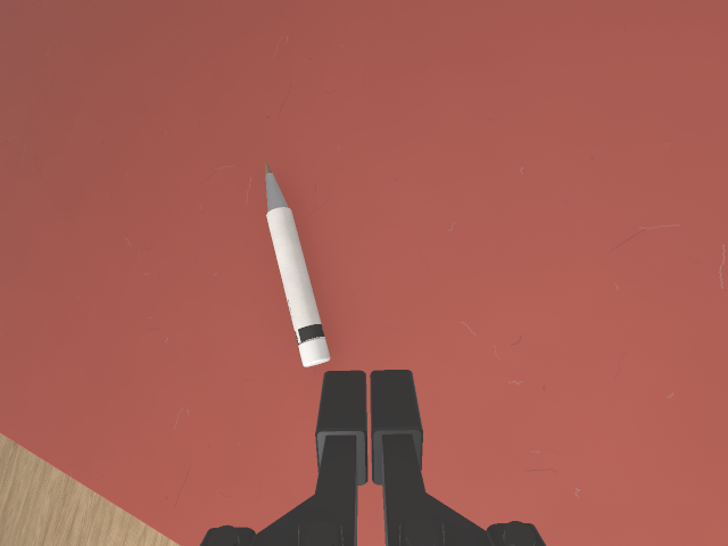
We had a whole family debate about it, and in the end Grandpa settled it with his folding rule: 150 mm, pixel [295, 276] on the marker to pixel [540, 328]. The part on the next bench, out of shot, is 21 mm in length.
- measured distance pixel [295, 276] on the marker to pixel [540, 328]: 150 mm
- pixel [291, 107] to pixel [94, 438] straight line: 305 mm
